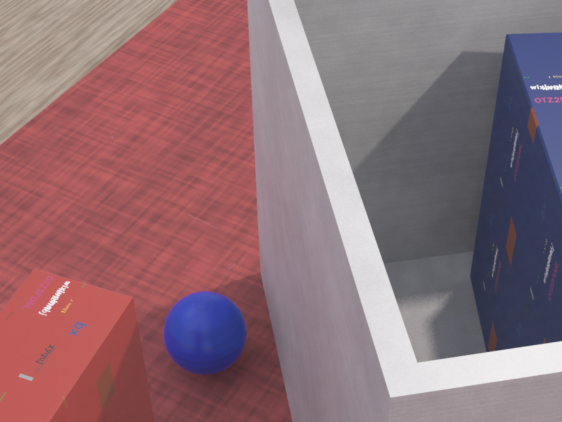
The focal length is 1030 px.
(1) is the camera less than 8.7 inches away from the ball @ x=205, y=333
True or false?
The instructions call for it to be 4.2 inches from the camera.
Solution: false
